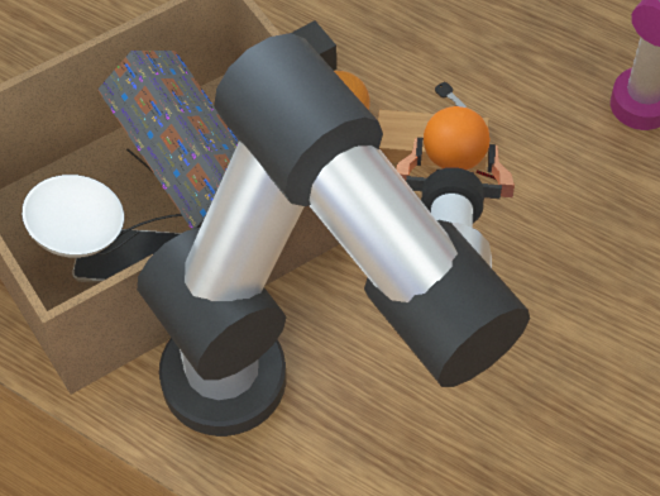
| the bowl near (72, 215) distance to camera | 5.4 ft |
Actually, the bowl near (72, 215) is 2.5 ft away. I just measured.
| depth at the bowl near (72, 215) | 2.5 ft |
